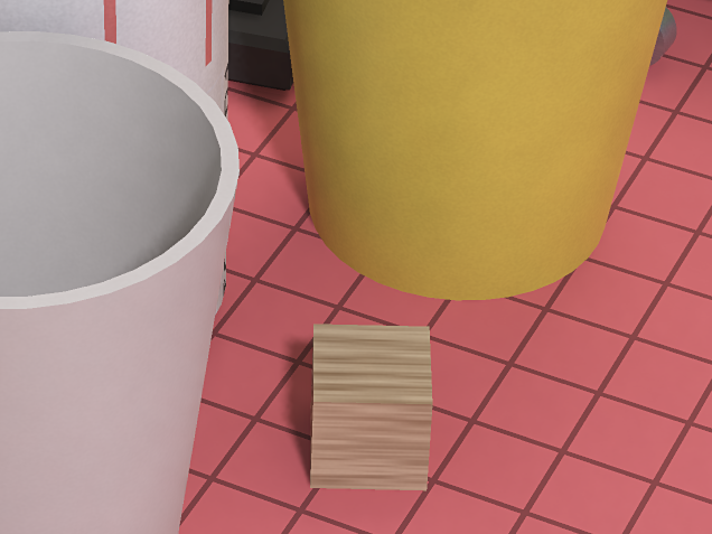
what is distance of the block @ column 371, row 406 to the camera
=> about 57 centimetres
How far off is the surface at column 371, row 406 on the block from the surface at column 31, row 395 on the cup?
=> about 10 centimetres
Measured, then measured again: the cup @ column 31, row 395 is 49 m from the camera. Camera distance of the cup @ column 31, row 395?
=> 49 m can't be right. It looks like about 49 centimetres.
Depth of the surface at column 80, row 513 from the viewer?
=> about 52 centimetres
